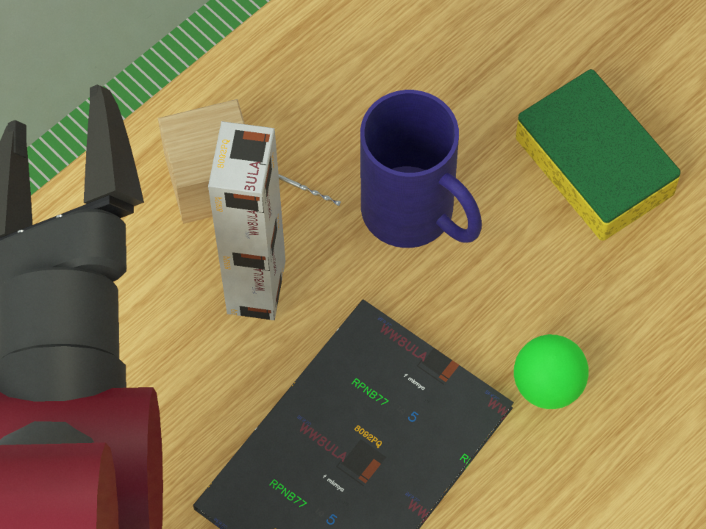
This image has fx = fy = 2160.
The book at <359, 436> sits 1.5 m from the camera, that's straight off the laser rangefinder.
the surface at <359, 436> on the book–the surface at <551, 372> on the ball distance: 0.14 m
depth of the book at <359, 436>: 1.5 m
